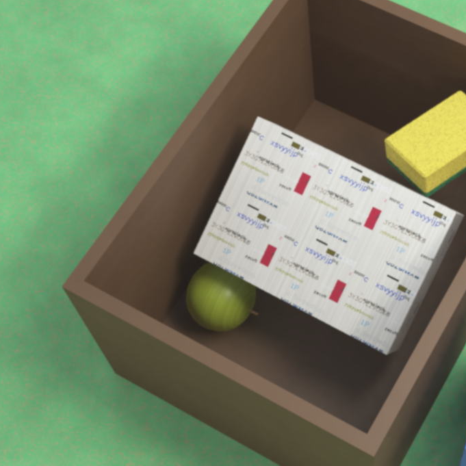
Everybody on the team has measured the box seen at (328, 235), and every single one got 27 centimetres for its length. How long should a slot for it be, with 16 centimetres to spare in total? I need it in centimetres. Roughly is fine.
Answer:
43 centimetres
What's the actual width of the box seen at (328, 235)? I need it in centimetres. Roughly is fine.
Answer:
18 centimetres
